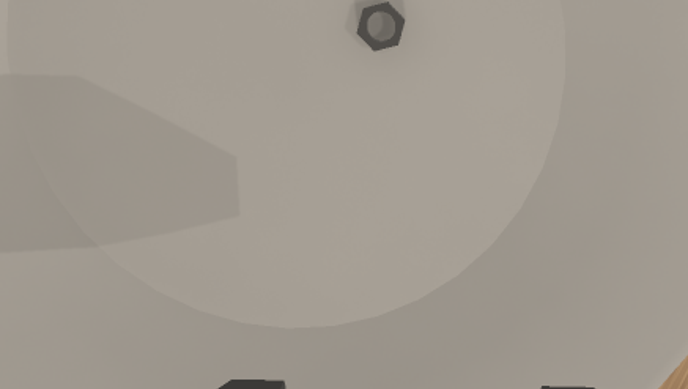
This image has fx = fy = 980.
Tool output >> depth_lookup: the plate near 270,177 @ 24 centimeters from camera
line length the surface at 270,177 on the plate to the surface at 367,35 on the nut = 4 centimeters
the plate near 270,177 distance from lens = 24 centimeters
